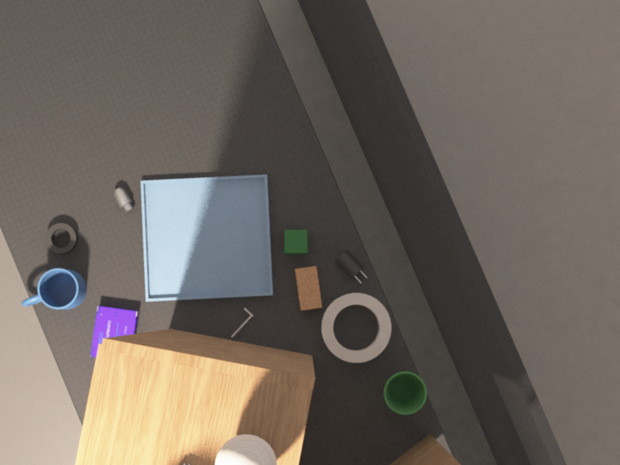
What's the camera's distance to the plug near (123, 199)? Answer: around 2.24 m
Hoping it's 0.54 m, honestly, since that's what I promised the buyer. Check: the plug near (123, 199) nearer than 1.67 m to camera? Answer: no
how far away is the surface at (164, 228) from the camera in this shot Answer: around 2.26 m
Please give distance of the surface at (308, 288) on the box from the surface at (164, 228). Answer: around 0.26 m
